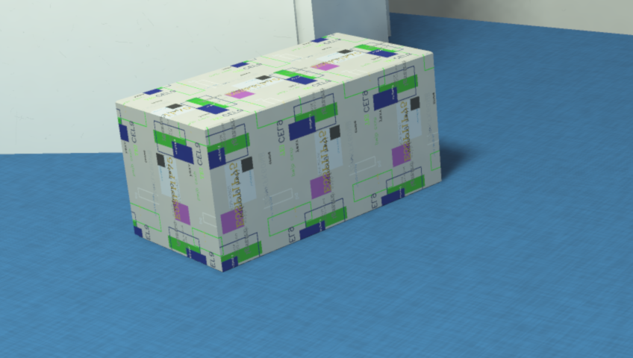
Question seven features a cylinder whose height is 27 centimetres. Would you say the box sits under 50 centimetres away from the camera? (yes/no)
no

